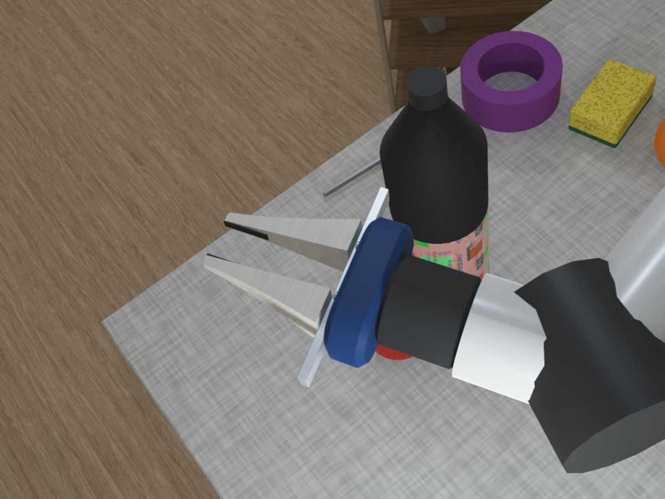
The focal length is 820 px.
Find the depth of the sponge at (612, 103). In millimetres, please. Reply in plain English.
Around 915 millimetres.
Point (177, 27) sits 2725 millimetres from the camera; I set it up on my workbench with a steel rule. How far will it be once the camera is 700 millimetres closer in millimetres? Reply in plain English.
That comes to 2025 millimetres.
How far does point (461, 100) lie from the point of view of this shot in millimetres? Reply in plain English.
The depth is 1076 millimetres.
